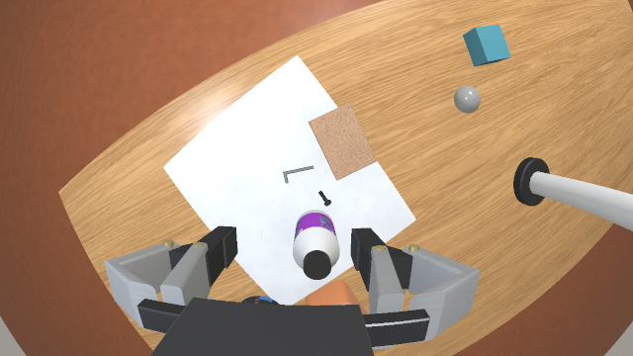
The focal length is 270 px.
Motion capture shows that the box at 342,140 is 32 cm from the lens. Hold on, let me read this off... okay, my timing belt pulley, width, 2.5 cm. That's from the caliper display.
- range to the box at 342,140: 32 cm
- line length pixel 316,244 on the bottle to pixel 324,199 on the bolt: 9 cm
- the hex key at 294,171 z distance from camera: 34 cm
